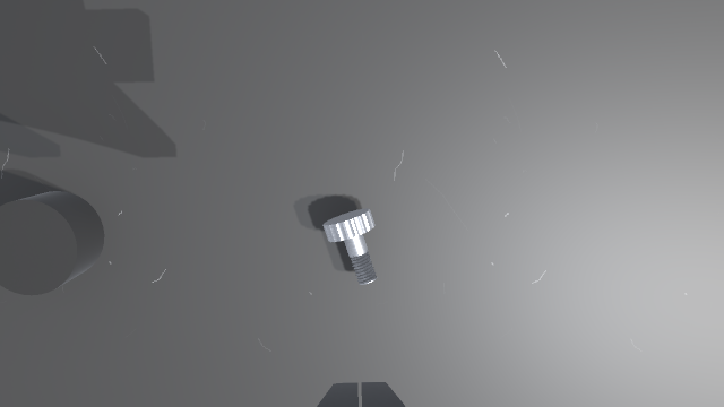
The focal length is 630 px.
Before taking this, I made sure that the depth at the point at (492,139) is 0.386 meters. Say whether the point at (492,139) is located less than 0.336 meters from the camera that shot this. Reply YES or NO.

NO.

